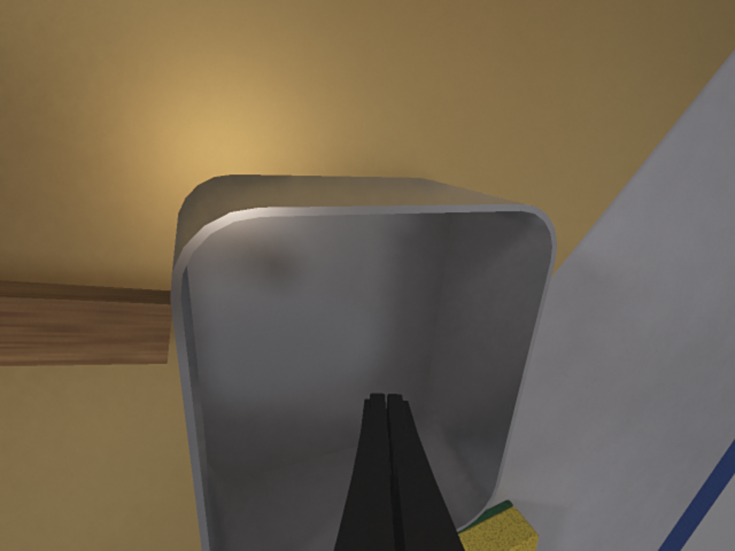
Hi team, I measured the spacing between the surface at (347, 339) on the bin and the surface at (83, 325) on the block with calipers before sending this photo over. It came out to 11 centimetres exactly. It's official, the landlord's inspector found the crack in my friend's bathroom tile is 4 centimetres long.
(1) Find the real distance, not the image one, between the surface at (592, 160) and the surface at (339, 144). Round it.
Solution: 16 centimetres
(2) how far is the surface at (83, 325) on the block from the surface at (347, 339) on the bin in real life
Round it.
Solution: 11 centimetres
